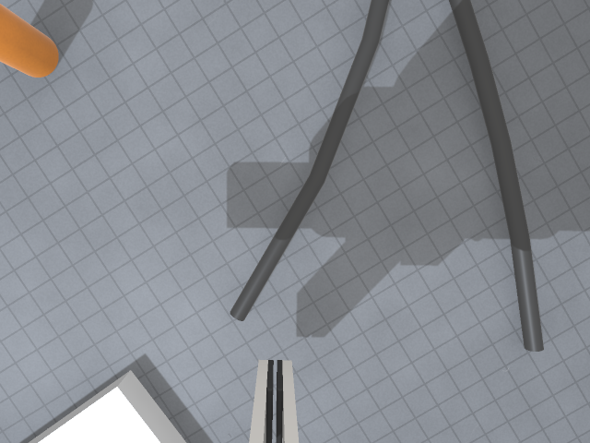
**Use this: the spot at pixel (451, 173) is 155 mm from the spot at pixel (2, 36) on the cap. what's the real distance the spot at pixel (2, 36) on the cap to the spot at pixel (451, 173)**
155 mm

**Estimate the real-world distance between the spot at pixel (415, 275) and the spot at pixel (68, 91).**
148 mm

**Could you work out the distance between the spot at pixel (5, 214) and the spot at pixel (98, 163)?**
41 mm

